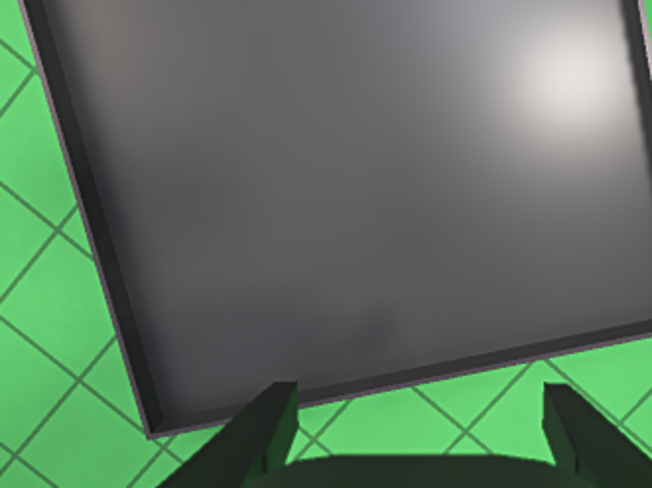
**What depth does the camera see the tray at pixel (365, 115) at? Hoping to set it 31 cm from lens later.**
~25.5 cm

